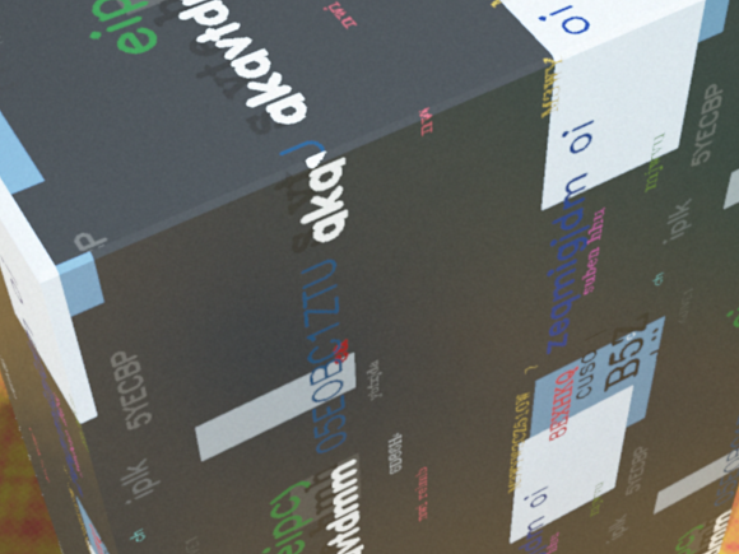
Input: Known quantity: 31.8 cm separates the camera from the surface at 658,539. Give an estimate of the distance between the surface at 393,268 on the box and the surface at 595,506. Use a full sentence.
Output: The distance from the surface at 393,268 on the box to the surface at 595,506 is 10.2 cm.
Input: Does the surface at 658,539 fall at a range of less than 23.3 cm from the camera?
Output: no
